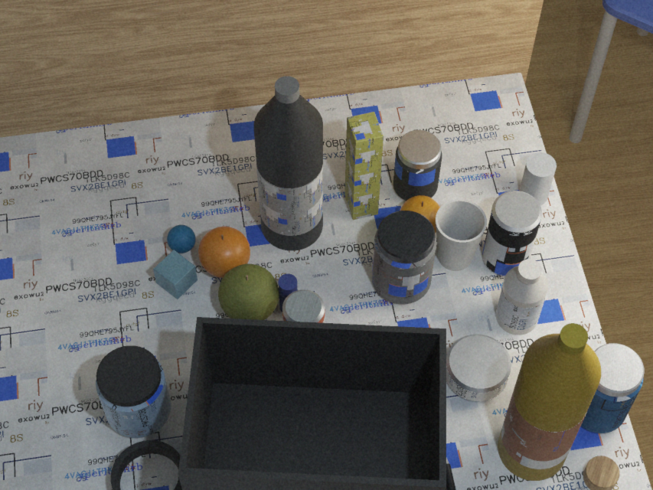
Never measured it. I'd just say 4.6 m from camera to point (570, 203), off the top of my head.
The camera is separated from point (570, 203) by 2.77 m.
